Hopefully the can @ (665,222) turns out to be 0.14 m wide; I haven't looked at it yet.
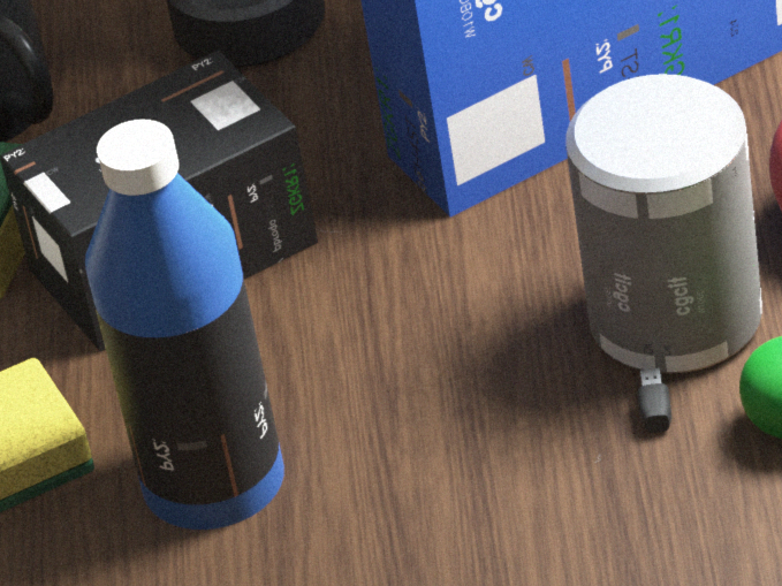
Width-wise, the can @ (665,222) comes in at 0.07 m.
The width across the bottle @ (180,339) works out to 0.06 m.
